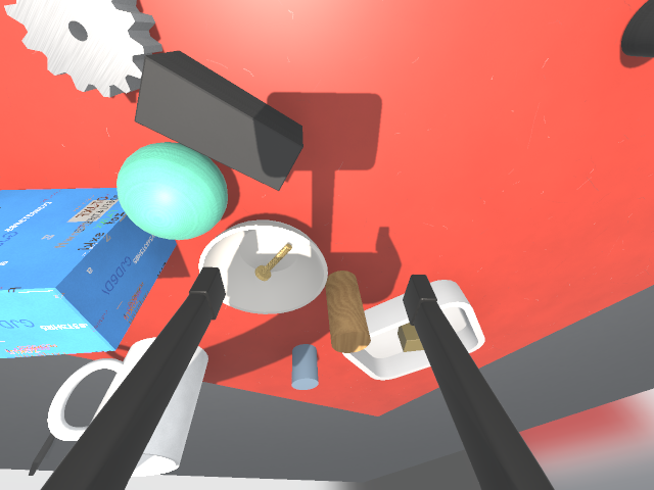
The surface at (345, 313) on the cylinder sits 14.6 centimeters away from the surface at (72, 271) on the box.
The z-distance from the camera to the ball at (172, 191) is 11.3 centimeters.
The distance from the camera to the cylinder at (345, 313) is 18.5 centimeters.
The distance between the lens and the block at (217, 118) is 10.5 centimeters.
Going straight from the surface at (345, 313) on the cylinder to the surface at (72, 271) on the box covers 14.6 centimeters.
